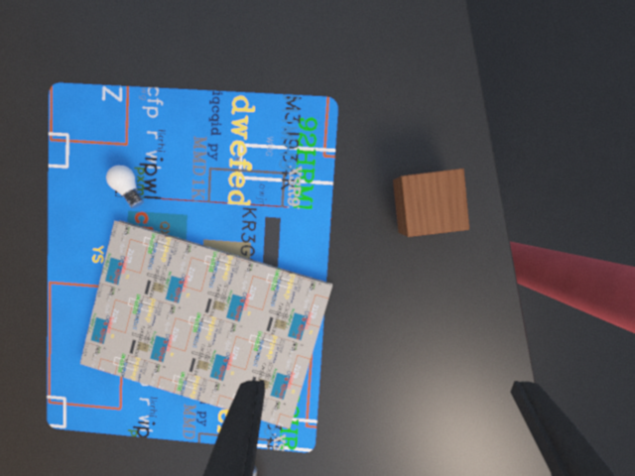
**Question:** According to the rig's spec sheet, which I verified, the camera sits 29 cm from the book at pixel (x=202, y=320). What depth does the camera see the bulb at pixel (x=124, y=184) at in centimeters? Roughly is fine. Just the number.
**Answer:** 28

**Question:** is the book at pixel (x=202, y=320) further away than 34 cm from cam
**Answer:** No

